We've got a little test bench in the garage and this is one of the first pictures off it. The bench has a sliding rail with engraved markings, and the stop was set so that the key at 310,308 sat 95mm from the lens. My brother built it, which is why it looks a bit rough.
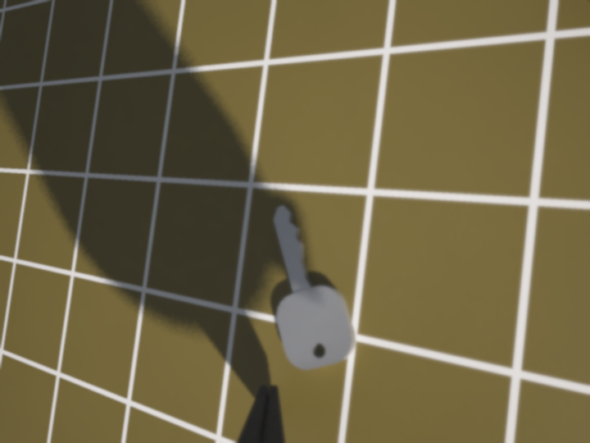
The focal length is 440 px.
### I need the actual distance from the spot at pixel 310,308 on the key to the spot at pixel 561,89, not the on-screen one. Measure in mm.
63

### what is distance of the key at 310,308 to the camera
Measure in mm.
95

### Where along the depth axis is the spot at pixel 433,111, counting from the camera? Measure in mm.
89

